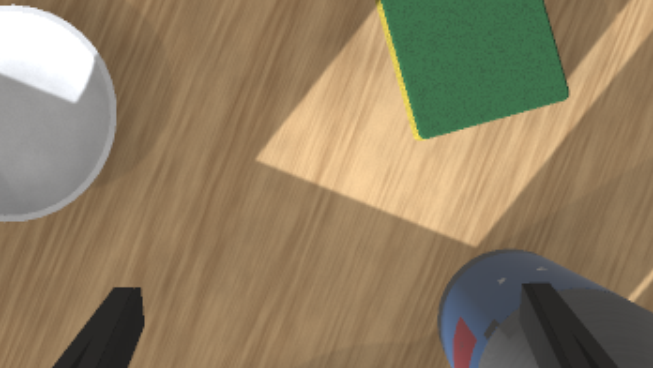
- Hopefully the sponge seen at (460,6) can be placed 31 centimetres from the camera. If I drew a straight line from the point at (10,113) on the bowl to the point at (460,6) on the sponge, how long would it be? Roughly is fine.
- 22 centimetres
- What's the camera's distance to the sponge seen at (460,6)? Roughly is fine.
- 35 centimetres
